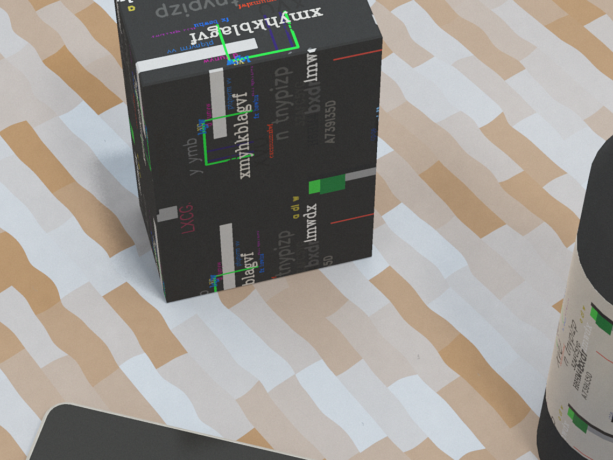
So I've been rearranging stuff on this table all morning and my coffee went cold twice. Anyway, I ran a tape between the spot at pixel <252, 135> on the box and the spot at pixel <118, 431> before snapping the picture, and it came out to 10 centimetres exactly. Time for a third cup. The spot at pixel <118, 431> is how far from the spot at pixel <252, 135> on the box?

10 centimetres

